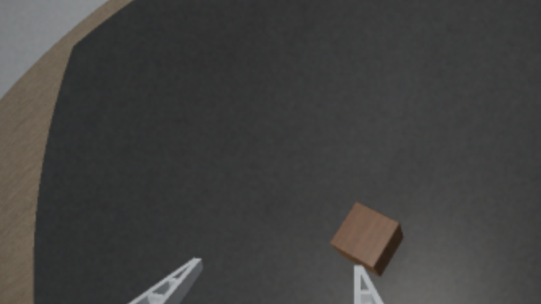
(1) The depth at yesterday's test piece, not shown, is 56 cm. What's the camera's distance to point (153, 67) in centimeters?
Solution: 40 cm
